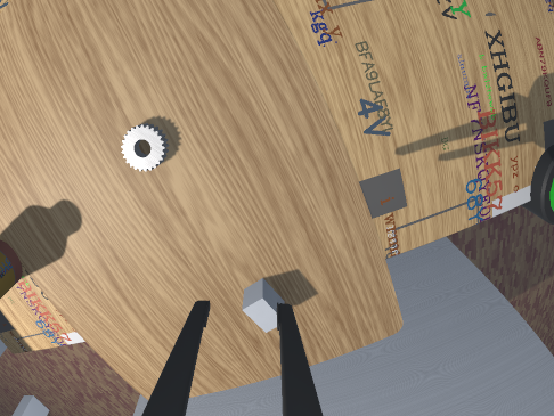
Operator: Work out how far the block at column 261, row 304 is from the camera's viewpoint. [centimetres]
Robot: 25.2 centimeters
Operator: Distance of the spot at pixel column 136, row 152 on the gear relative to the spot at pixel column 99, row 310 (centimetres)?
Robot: 19.5 centimeters
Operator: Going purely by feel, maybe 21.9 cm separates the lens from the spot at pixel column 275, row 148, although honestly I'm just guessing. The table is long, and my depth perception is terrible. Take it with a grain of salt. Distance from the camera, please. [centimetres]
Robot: 23.5 centimeters
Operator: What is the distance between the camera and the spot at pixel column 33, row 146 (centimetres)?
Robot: 22.1 centimeters
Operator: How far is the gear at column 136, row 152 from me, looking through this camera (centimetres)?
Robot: 22.2 centimeters
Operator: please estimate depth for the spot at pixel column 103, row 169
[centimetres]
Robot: 23.4 centimeters
